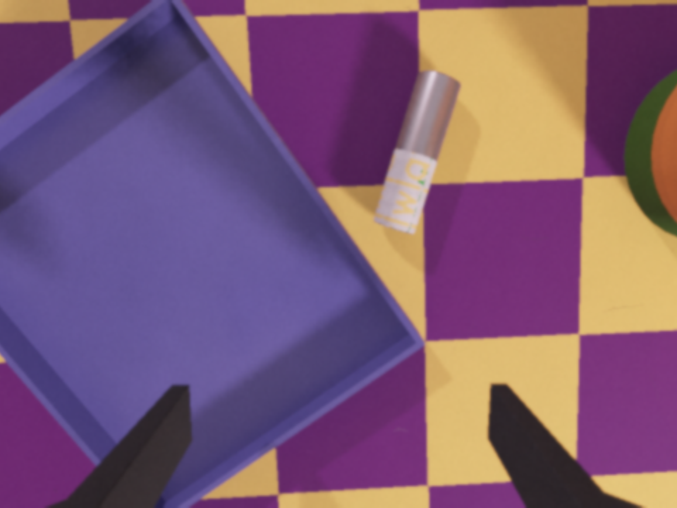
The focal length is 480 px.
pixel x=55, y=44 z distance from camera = 15.8 cm
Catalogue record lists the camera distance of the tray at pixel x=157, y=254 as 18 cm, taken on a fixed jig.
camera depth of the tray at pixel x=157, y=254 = 18 cm
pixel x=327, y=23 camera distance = 17.1 cm
